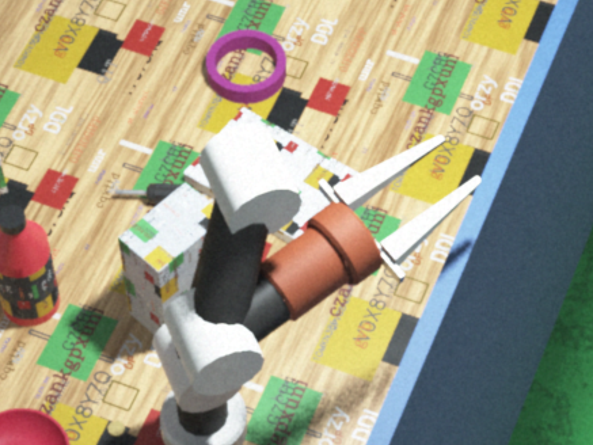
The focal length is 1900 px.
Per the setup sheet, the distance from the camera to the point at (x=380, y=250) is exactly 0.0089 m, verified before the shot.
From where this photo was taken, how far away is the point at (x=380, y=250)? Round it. I think there's been a mix-up: it looks like 1.8 m, not 0.0089 m.
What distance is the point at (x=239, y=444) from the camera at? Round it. ~2 m.
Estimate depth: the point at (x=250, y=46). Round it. ~2.4 m.
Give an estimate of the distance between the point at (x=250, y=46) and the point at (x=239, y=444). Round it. ~0.6 m.
